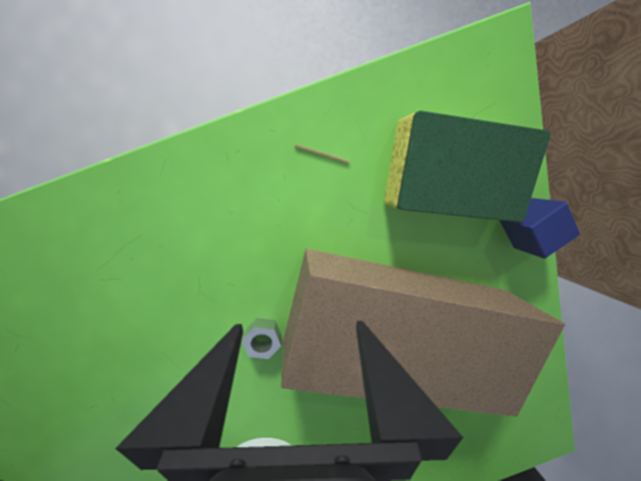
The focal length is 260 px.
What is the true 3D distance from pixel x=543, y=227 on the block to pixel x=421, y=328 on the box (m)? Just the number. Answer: 0.139
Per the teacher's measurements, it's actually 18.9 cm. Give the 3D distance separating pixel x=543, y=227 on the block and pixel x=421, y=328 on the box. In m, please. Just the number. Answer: 0.189
